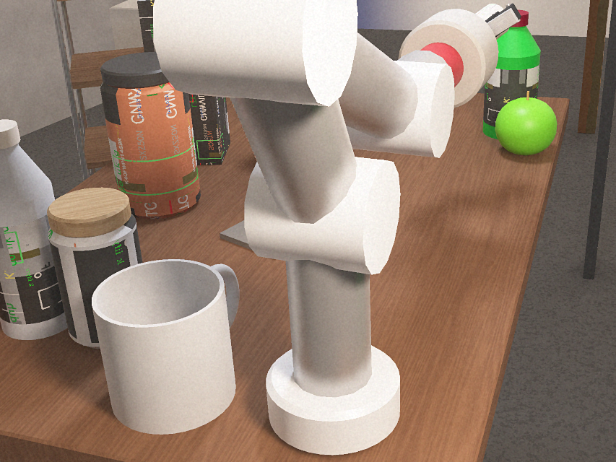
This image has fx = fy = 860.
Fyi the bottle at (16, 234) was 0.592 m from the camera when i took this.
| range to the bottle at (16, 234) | 0.592 m |
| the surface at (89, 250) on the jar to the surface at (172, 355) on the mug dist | 0.113 m |
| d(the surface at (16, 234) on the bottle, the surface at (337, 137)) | 0.286 m |
